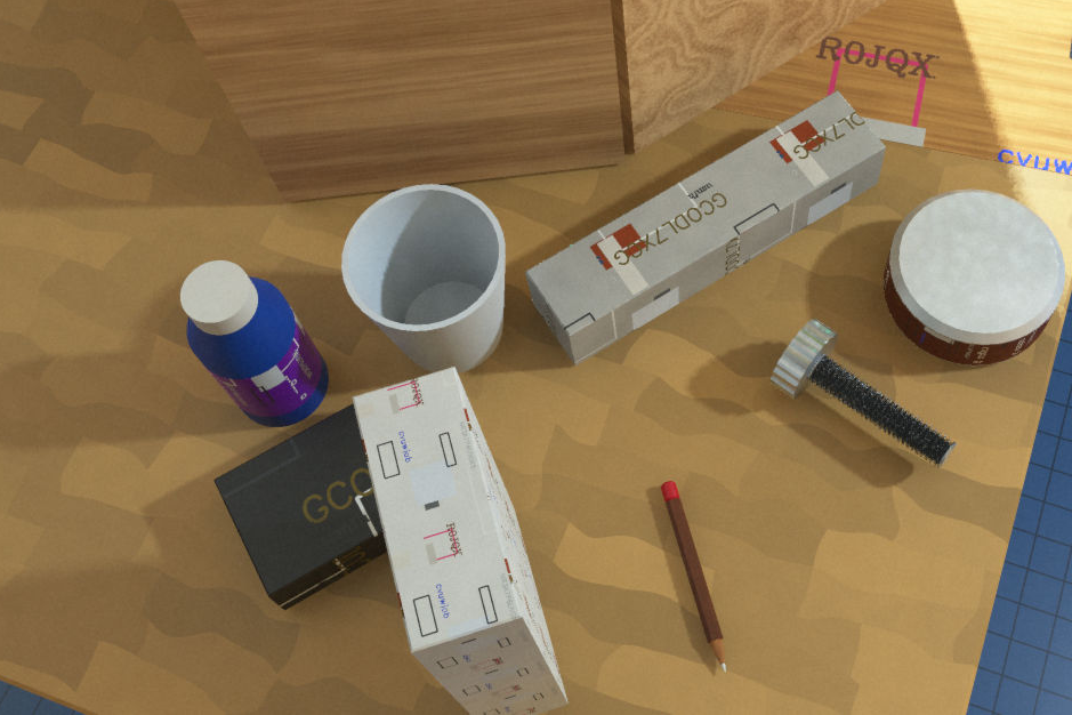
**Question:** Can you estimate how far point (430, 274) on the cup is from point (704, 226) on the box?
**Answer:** About 14.2 cm.

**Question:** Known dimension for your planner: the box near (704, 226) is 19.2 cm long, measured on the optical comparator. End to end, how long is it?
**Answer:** 19.2 cm.

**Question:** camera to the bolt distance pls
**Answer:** About 65.5 cm.

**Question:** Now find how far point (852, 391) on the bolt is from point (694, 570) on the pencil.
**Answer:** About 11.2 cm.

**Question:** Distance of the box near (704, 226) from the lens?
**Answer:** About 68.2 cm.

